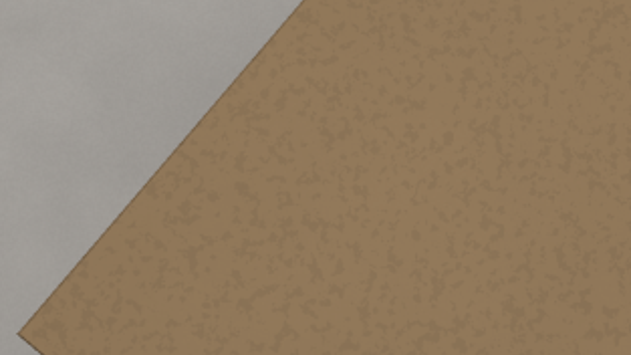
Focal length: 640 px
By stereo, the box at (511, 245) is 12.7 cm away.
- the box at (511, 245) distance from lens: 12.7 cm
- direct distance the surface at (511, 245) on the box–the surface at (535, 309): 1.4 cm
